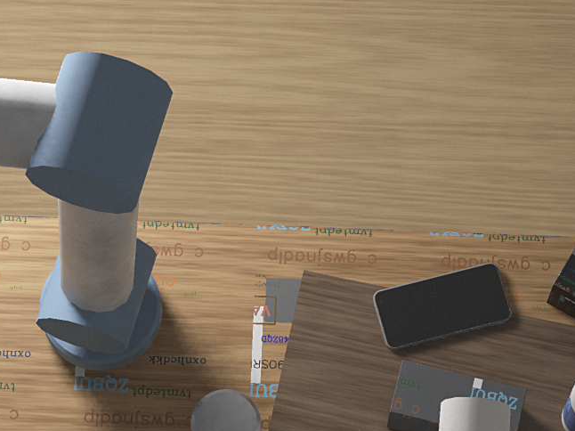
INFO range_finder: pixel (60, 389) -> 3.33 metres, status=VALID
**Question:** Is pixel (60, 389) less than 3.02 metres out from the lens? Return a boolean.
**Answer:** False

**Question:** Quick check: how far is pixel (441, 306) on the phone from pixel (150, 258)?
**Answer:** 0.39 metres.

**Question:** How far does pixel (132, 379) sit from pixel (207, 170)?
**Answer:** 0.99 metres.

